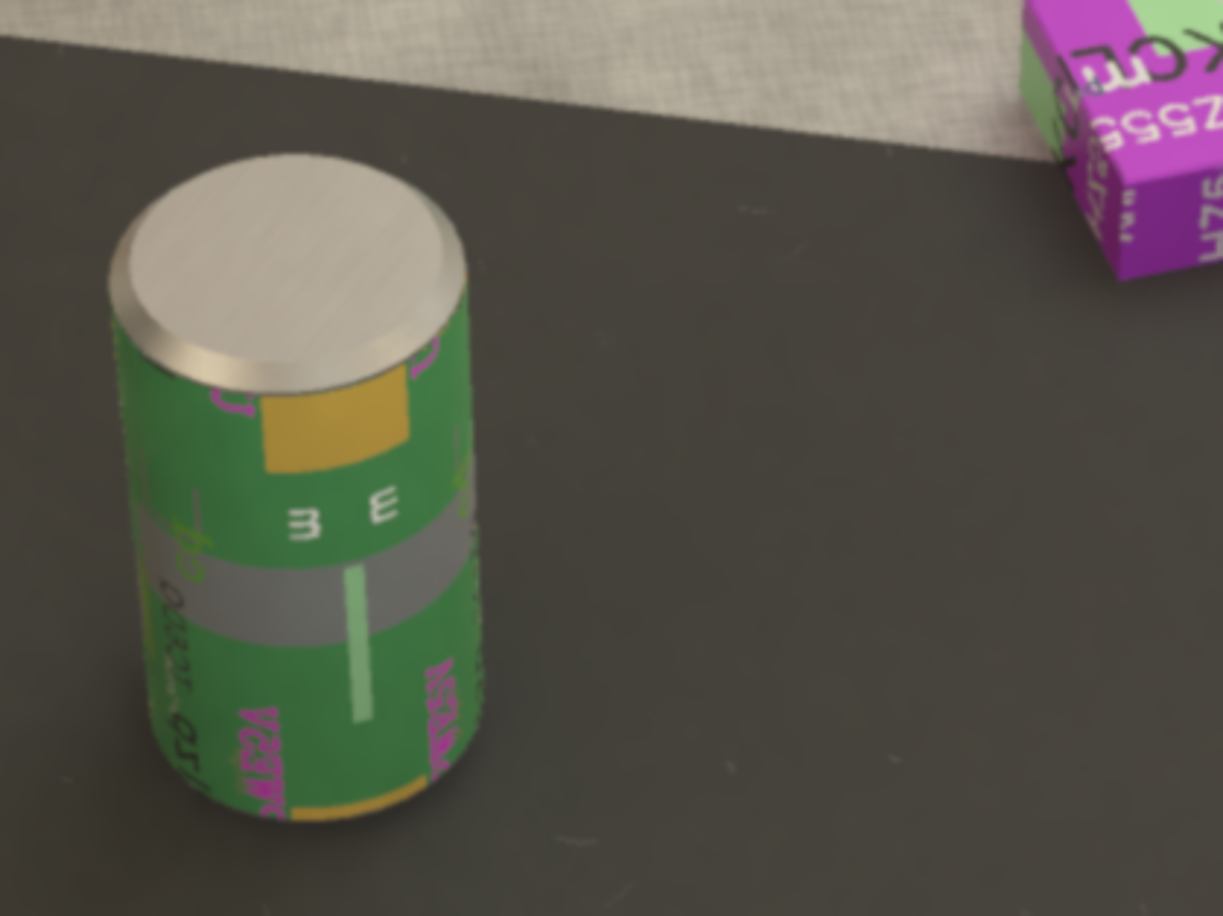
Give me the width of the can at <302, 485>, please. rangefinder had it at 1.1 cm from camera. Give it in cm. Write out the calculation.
1.1 cm can't be right, so I'll go by the picture.
Depth ≈ 107.5 cm
Endpoints: (130, 496), (474, 481)
Span in the image = √((474 - 130)² + (496 - 481)²) = 344 px
Focal length ≈ 5700 px
Actual span = depth × span in the image / focal length = 107.5 × 344 / 5700 = 6.5 cm
